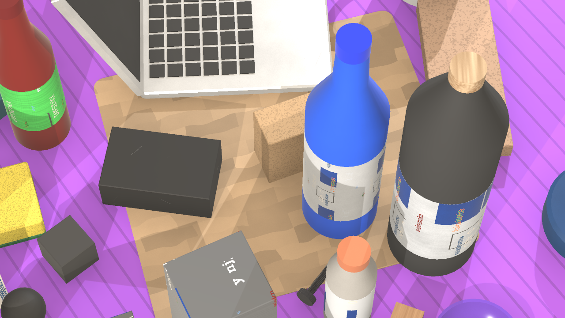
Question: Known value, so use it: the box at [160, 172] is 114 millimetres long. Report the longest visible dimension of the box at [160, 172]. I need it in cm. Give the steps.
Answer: Actual size ~ 11.4 cm (given)
There's nothing to calculate: the length is 11.4 cm.
